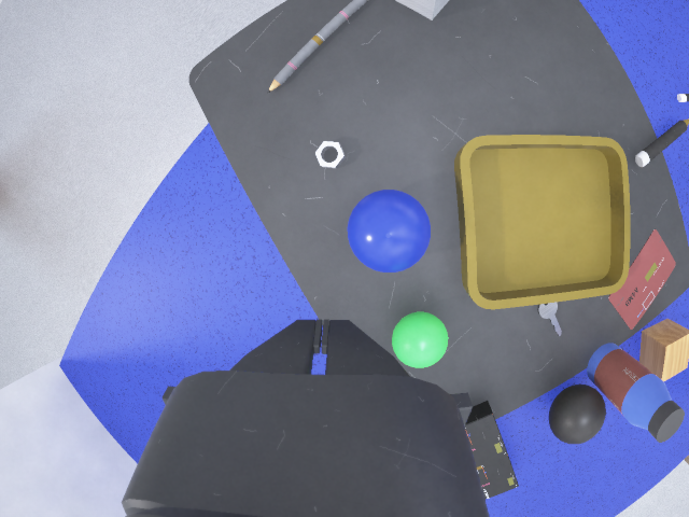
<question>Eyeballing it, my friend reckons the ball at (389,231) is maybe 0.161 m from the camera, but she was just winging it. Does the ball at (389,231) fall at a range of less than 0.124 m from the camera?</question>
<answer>No</answer>
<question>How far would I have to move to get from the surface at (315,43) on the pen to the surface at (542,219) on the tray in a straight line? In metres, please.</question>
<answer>0.228 m</answer>
